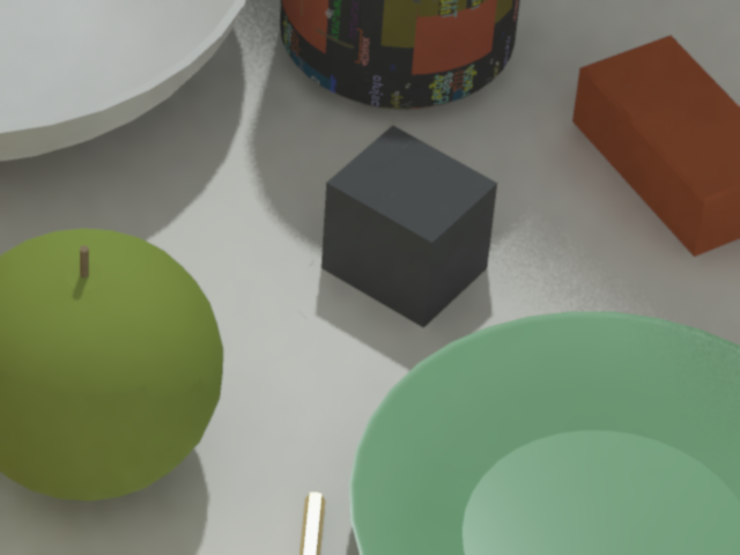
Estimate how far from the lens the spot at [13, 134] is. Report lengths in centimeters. 90.9cm
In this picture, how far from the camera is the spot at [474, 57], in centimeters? 97.9cm
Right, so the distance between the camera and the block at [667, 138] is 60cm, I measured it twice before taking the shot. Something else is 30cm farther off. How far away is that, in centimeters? 90cm
